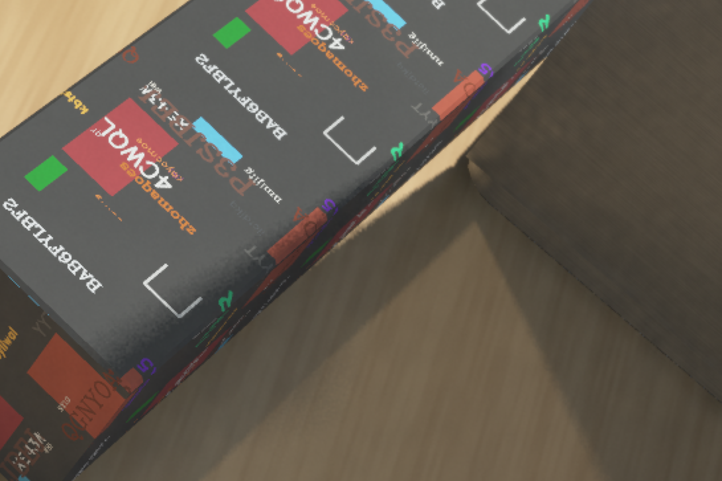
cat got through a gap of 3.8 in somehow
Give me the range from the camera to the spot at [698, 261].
Approx. 22.8 in

